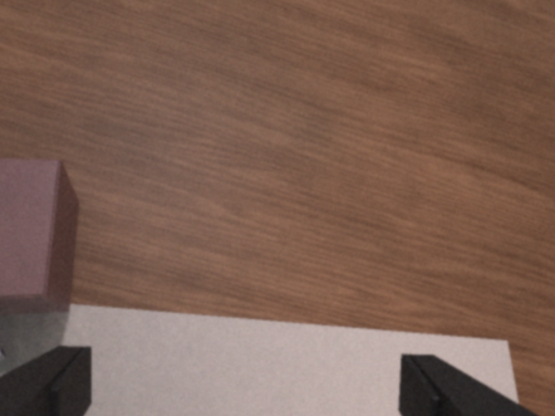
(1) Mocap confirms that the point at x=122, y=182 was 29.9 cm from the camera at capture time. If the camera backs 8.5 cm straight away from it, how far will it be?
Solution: 38.4 cm
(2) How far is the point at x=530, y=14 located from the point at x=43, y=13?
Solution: 52 cm
